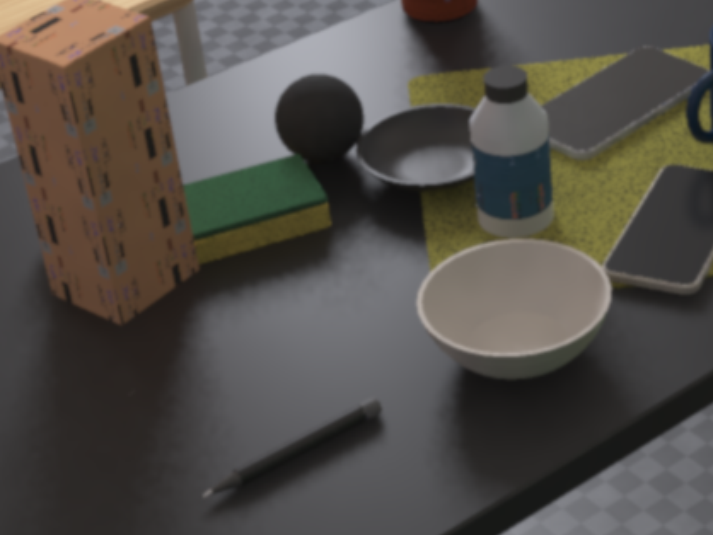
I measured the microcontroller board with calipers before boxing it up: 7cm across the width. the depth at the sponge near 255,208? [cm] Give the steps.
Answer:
Actual size ~ 9.4 cm
Edges: (191, 224), (321, 189)
Size in the image = sqrt((321 - 191)**2 + (224 - 189)**2) = 135 px
Focal length ~ 1890 px
Distance from the camera = focal length * actual size / size in the image = 1890 * 9.4 / 135 = 131.6 cm
